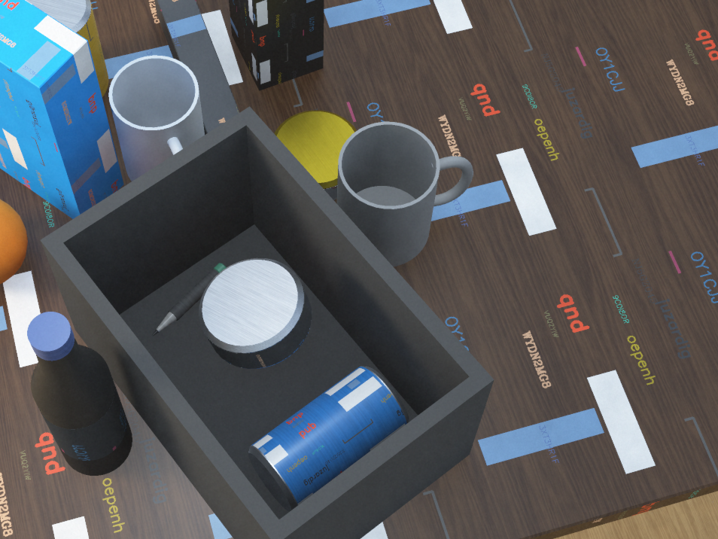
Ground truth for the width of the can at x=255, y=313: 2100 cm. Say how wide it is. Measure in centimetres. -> It looks closer to 8.3 cm, so I'd double-check that 2100 cm.
